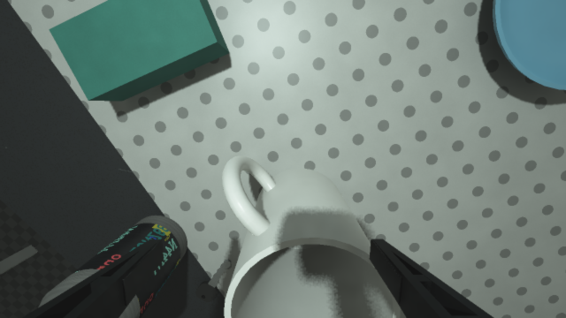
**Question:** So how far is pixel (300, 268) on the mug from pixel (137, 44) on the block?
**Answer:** 0.2 meters

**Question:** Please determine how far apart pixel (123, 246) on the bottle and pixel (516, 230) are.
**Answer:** 0.328 meters

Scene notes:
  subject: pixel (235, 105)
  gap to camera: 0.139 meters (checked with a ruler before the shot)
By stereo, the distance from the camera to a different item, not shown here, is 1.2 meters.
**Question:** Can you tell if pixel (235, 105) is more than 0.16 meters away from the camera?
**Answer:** no

